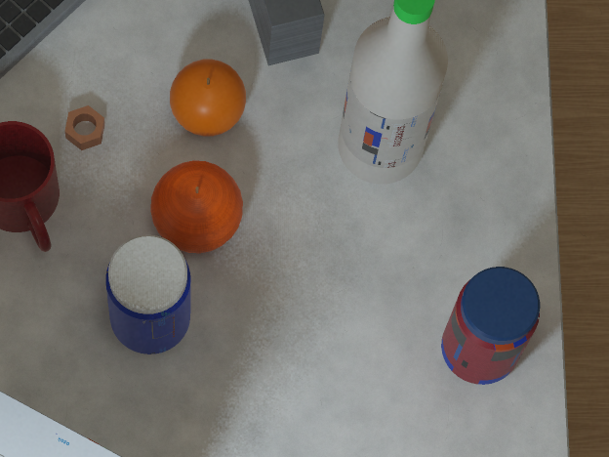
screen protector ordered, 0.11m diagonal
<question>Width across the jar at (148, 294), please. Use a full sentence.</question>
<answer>The width across the jar at (148, 294) works out to 0.07m.</answer>
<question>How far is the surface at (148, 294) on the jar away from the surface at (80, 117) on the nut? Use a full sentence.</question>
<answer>The straight-line distance between the surface at (148, 294) on the jar and the surface at (80, 117) on the nut is 0.24m.</answer>
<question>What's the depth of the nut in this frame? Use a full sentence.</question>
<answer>Along the camera's viewing axis, the nut is 1.9m out.</answer>
